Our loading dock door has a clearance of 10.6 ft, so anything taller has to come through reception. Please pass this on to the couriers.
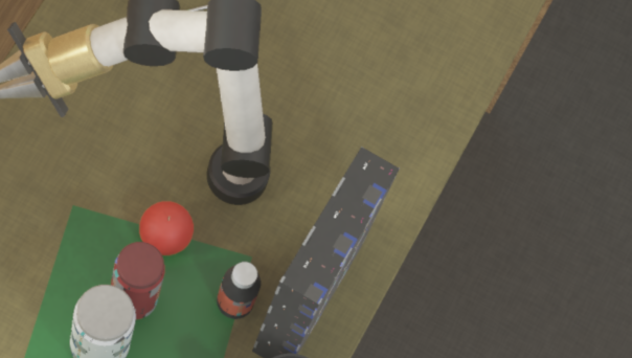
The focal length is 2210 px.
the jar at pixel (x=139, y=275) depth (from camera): 8.8 ft
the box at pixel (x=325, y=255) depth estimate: 8.4 ft
